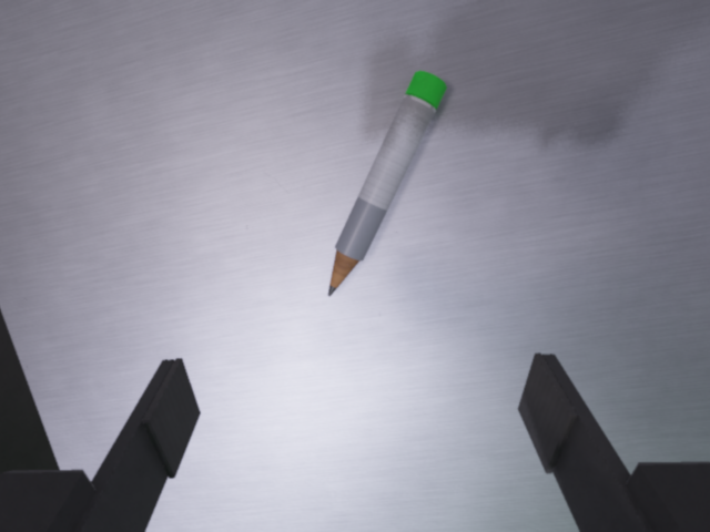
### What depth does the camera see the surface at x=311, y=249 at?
Around 8.7 inches.

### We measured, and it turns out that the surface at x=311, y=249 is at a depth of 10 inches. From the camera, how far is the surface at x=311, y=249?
From what you told me, 10 inches.

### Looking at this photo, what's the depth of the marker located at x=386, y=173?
The camera is 8.6 inches from the marker located at x=386, y=173.

